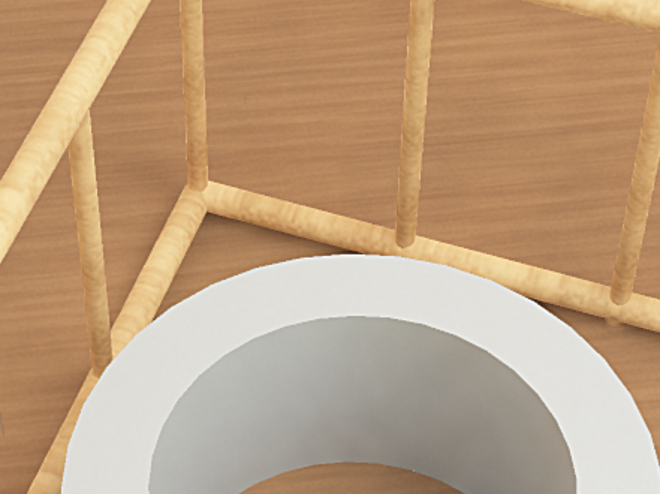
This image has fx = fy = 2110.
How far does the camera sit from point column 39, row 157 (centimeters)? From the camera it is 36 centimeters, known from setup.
36
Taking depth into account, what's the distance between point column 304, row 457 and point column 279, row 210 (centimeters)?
6.4
